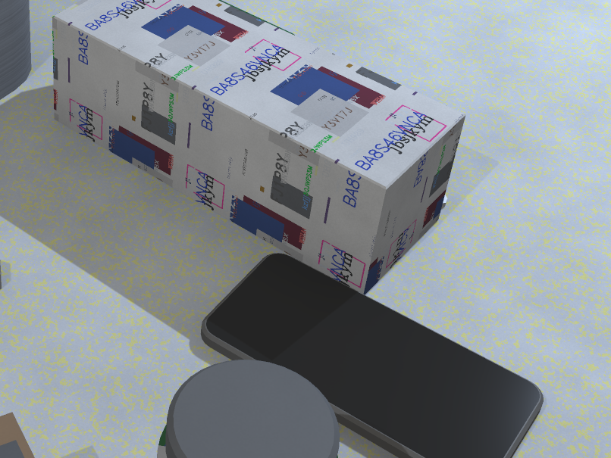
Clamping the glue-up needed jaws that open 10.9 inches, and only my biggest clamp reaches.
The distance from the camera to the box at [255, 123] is 21.6 inches.
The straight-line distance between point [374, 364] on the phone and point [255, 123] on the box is 4.8 inches.
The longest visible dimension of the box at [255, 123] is 8.7 inches.
